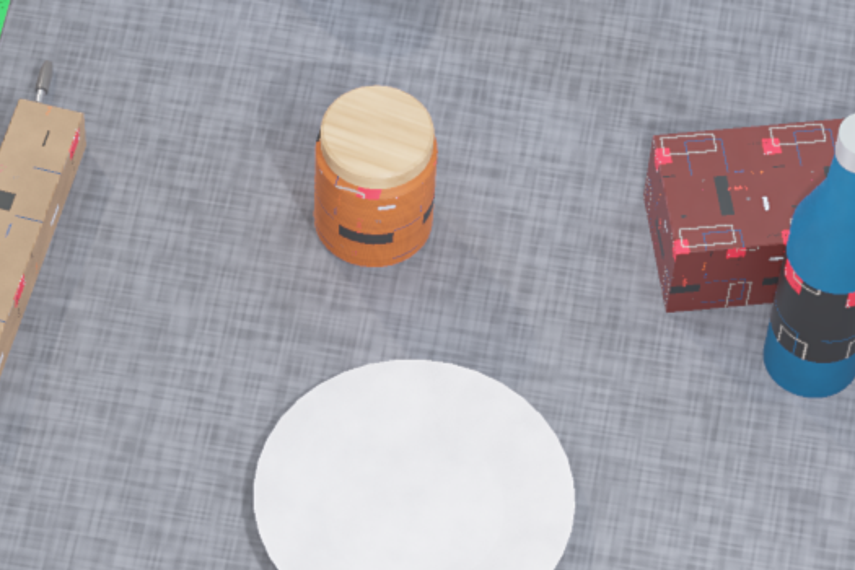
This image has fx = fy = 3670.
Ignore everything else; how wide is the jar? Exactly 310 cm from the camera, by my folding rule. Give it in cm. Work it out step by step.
Distance from the camera = 310.0 cm, as given
Edges: (315, 176), (435, 176)
Apparent size = 435 − 315 = 120 px
True size = distance from the camera × apparent size ÷ focal length = 310.0 × 120 ÷ 3670 = 10.1 cm
